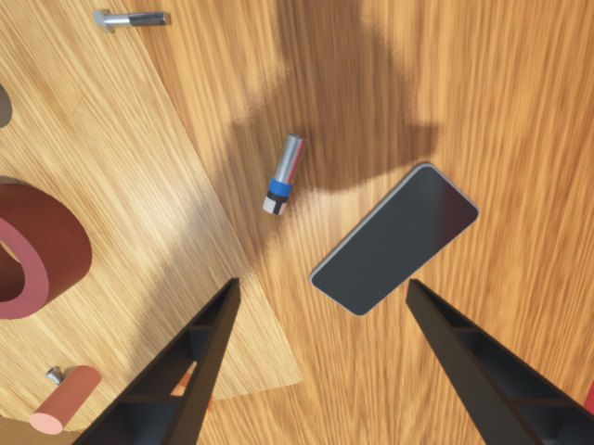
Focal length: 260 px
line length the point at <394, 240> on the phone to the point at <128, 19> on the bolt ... 26.3cm
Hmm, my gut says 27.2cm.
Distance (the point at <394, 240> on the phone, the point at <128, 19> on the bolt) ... 26.3cm
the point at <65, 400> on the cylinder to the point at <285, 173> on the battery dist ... 35cm
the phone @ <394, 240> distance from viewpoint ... 23.7cm
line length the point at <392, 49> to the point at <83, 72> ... 23.5cm
